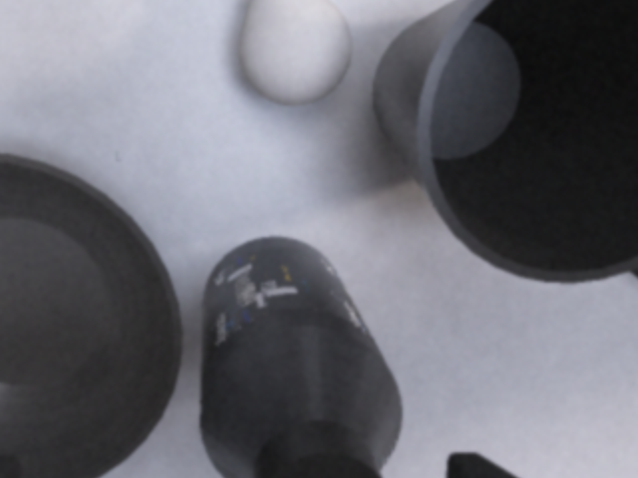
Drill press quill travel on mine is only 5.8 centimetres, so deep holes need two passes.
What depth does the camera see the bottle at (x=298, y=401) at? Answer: 16.8 centimetres
